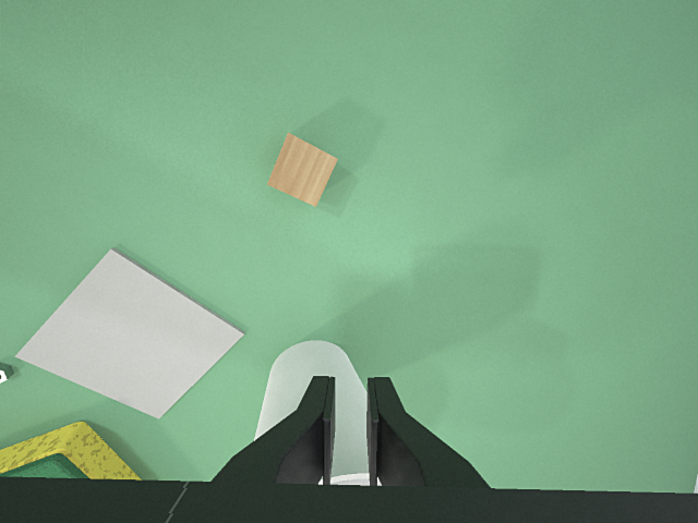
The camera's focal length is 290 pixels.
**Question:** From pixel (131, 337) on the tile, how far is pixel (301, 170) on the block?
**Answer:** 13.7 centimeters

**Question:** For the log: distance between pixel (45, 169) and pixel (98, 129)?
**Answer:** 3.1 centimeters

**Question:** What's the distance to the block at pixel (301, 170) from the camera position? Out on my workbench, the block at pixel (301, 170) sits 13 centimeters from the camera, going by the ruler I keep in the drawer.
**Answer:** 13 centimeters

